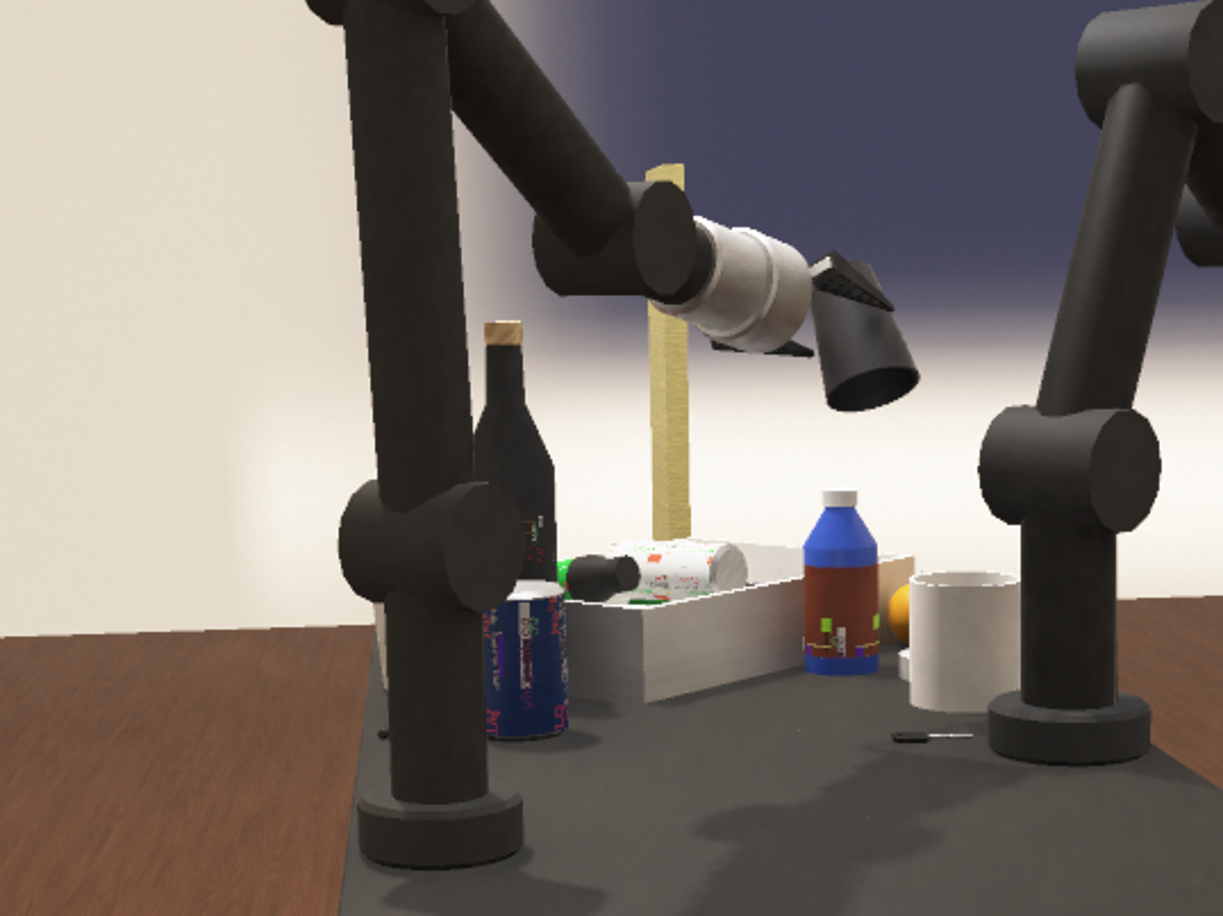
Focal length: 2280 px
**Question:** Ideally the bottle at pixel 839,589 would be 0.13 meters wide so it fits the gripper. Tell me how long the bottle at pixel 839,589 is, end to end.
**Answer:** Around 0.15 meters

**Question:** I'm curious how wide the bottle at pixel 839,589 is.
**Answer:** Around 0.06 meters

